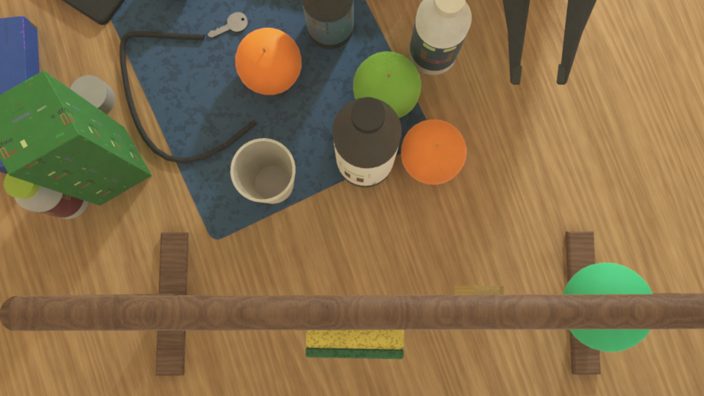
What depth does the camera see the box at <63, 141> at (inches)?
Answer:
23.1 inches.
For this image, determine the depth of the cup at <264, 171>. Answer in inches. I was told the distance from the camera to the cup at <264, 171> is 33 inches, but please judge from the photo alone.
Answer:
31.2 inches.
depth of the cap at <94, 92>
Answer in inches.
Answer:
30.8 inches.
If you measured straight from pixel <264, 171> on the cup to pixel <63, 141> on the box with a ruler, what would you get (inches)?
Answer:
9.9 inches.
